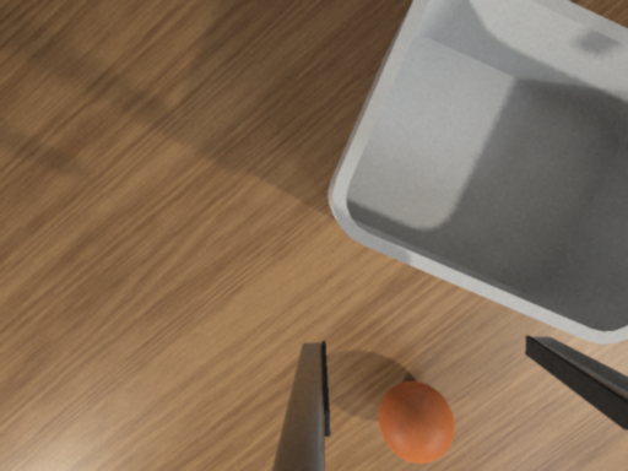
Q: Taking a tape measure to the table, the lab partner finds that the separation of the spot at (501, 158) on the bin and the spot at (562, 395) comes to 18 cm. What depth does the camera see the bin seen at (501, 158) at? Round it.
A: ~25 cm
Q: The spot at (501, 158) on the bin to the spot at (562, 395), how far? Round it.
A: 18 cm
